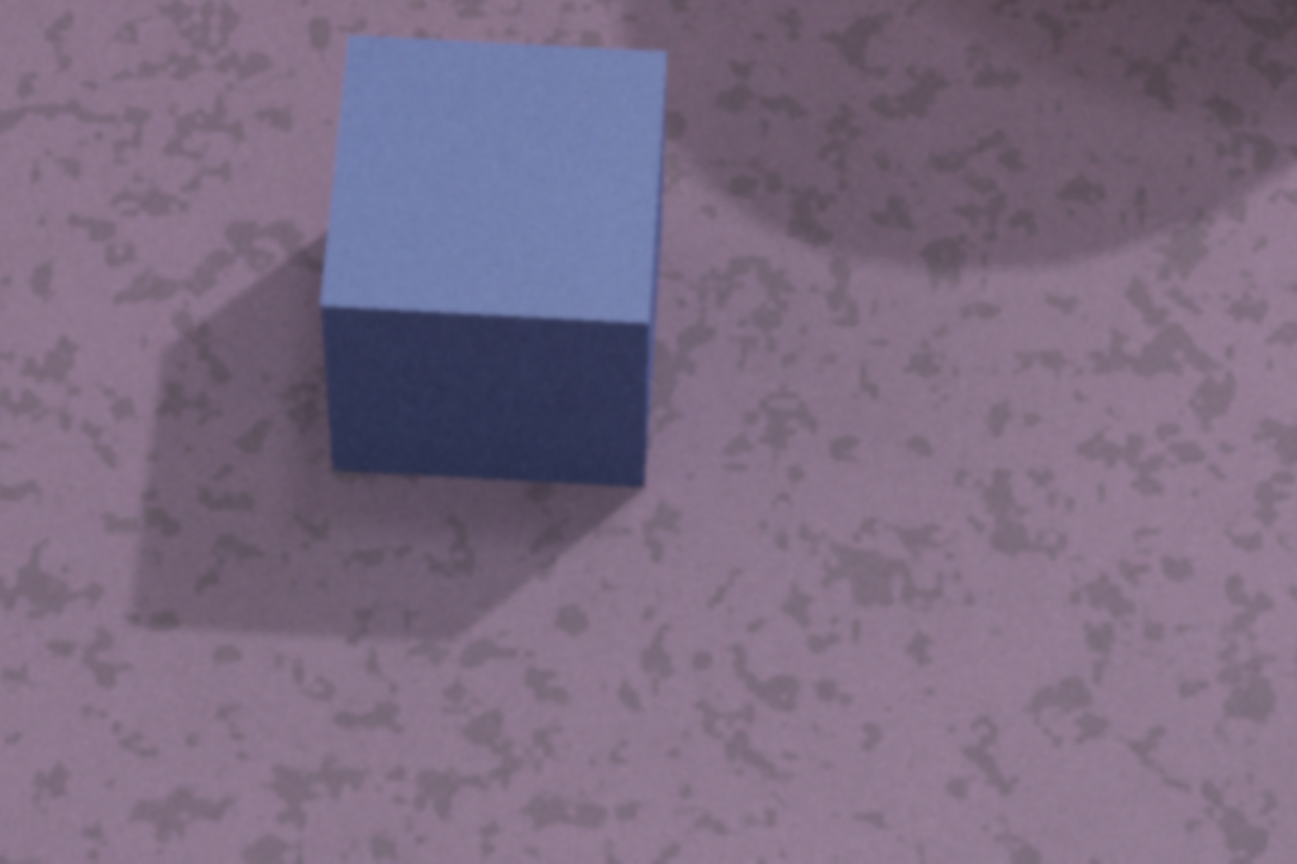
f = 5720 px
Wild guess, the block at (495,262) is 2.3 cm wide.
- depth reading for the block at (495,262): 44.9 cm
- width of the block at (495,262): 2.6 cm
